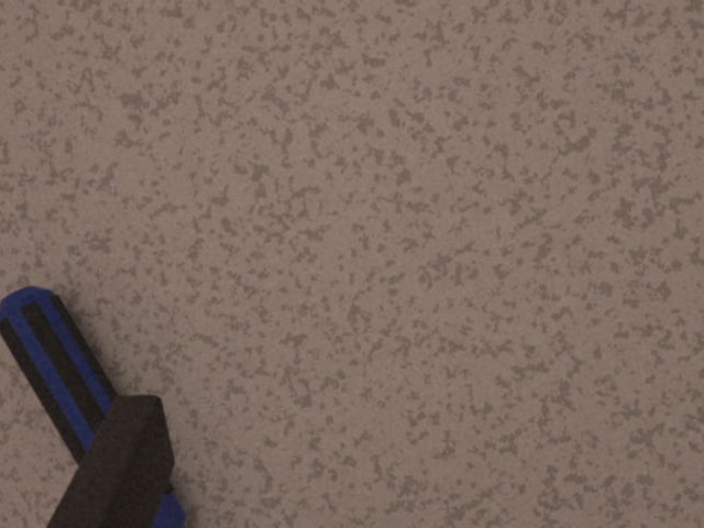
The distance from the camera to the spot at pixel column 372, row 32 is 16.5cm.
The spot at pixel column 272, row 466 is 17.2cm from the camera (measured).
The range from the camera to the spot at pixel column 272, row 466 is 17.2cm.
